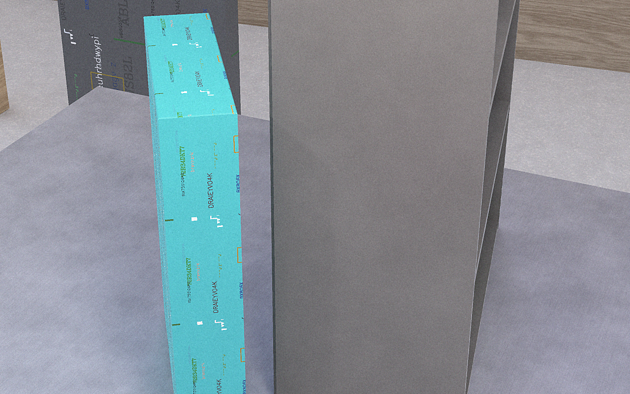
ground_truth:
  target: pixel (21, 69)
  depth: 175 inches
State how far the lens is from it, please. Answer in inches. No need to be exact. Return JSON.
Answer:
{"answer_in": 175}
